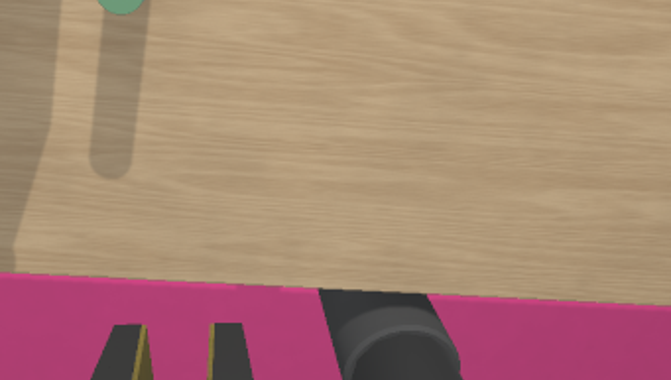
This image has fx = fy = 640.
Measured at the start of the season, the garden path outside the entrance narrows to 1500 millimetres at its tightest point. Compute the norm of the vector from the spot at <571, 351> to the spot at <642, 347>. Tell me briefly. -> About 186 millimetres.
